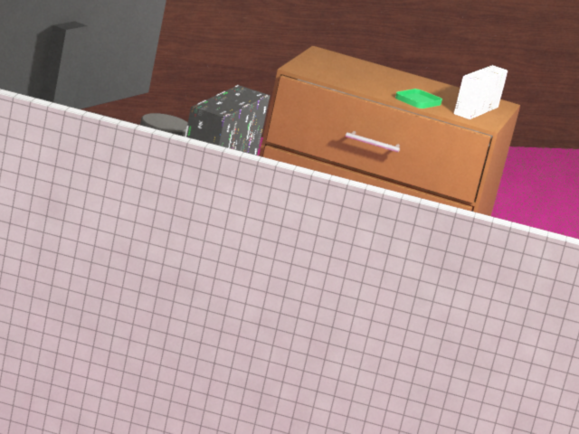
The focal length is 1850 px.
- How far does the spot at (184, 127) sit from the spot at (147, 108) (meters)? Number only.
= 3.31
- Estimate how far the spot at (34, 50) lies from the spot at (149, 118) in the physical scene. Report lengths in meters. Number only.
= 0.26
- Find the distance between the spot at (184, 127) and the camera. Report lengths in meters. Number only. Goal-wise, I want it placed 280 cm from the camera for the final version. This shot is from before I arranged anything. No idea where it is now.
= 2.98
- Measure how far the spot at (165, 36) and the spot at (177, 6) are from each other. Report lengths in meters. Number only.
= 0.11
